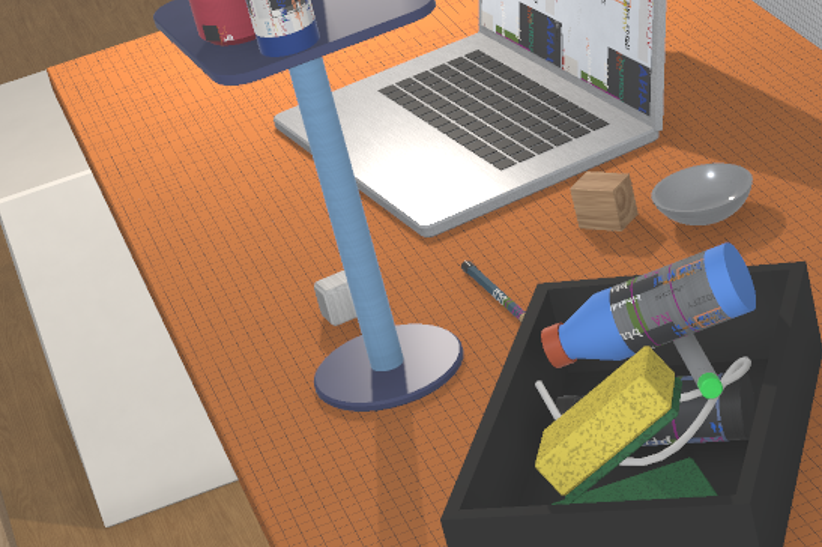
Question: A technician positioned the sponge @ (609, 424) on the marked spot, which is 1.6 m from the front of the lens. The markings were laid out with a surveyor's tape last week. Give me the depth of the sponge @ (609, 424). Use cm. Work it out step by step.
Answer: Depth = 160.0 cm (given)
No estimate is needed, so the answer is 160.0 cm.
